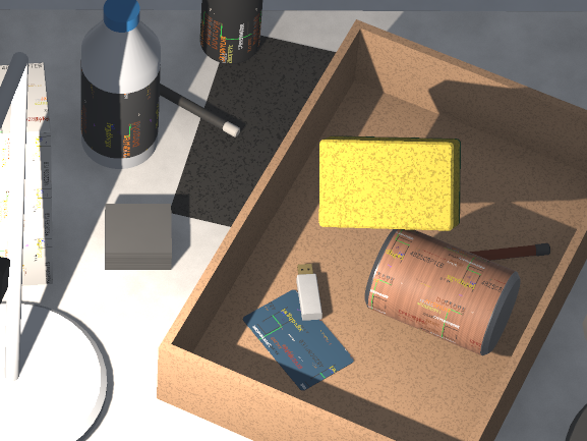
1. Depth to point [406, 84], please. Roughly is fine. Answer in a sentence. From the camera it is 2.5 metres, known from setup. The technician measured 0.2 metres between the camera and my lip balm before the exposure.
Relative to the camera, point [406, 84] sits at a depth of 2.5 metres.
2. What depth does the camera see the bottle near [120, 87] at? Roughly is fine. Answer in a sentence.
In camera coordinates, the bottle near [120, 87] has a depth of 2.4 metres.
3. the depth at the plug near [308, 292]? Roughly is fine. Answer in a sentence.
In camera coordinates, the plug near [308, 292] has a depth of 2.4 metres.
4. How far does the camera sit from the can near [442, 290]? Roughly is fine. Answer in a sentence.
The distance from the camera to the can near [442, 290] is 2.3 metres.
